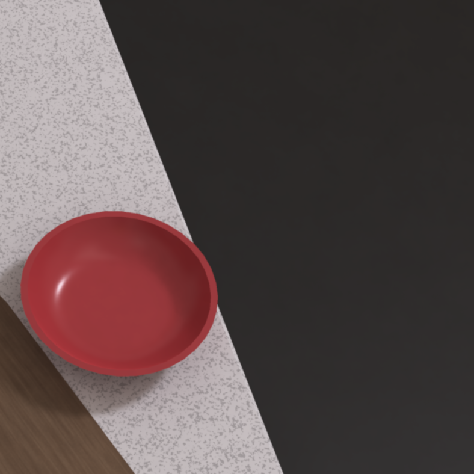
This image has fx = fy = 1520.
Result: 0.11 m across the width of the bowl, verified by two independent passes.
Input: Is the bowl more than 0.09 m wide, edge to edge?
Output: yep
